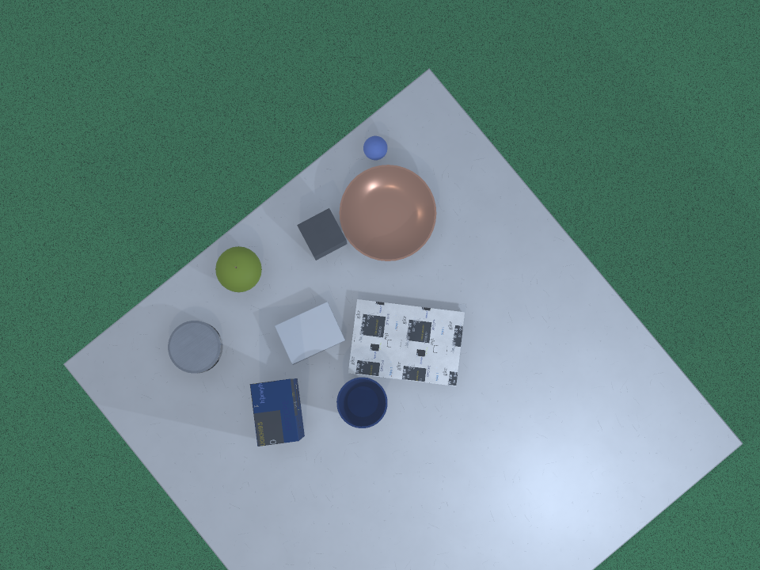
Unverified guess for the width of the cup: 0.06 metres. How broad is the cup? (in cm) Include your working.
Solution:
Distance from the camera ≈ 194.7 cm
Endpoints: (340, 413), (384, 391)
Span in pixels = √((384 − 340)² + (413 − 391)²) = 49 px
Focal length ≈ 1220 px
True span = distance from the camera × span in pixels / focal length = 194.7 × 49 / 1220 = 7.8 cm
